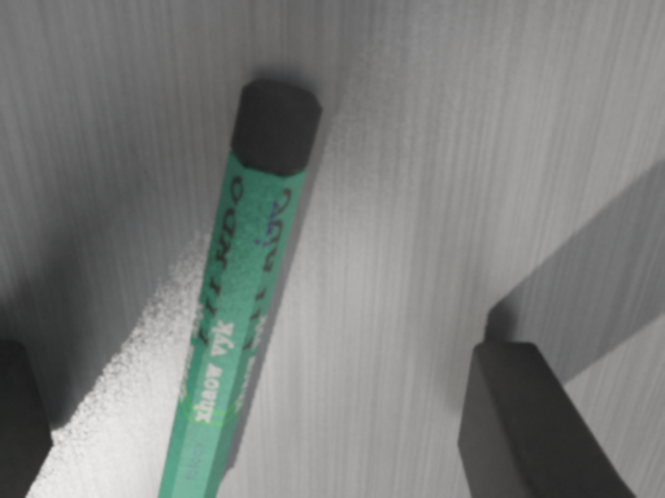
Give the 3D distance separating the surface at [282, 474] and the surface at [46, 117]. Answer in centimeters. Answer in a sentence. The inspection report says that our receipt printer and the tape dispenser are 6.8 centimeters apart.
A string stretched from the surface at [282, 474] to the surface at [46, 117] would measure 6.8 centimeters.
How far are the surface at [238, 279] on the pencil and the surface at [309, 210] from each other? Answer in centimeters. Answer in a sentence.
The straight-line distance between the surface at [238, 279] on the pencil and the surface at [309, 210] is 1.4 centimeters.
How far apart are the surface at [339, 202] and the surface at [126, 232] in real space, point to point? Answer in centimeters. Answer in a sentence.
The surface at [339, 202] and the surface at [126, 232] are 2.9 centimeters apart.
